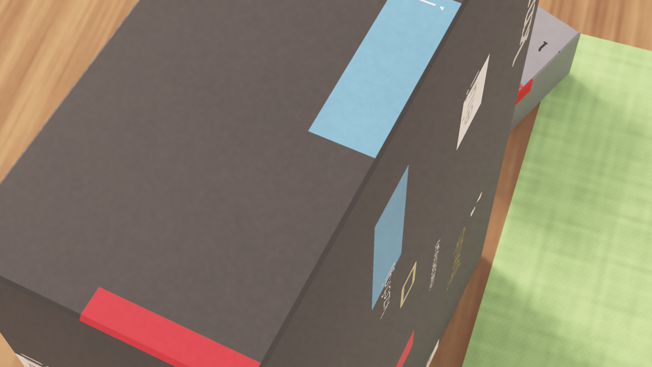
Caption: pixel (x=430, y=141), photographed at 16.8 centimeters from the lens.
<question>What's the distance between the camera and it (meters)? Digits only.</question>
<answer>0.168</answer>
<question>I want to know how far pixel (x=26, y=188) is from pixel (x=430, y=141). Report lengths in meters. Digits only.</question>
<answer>0.063</answer>
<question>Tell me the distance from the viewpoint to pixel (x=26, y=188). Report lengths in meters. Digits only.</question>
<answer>0.138</answer>
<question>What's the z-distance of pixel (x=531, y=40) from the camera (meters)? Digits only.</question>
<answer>0.334</answer>
